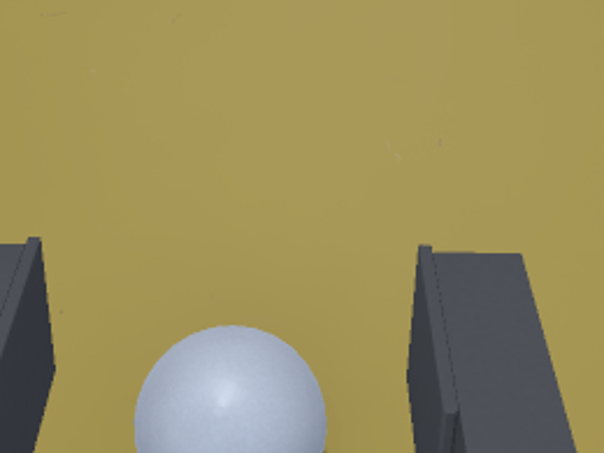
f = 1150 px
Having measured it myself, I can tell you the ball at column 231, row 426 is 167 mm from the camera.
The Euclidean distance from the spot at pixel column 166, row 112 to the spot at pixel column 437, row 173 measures 51 mm.
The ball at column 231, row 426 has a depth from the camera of 167 mm.
